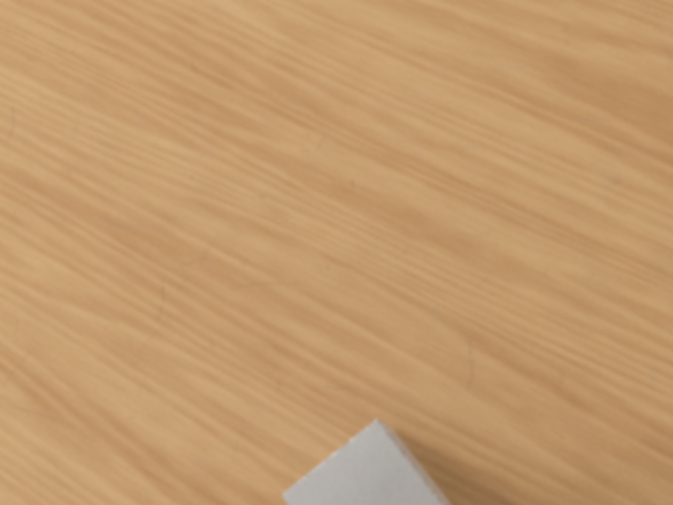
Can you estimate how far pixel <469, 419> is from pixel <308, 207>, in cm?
8.1 centimetres.
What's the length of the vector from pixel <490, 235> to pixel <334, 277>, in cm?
4.7 centimetres.
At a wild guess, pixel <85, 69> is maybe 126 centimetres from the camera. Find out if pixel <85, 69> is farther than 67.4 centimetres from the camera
No.
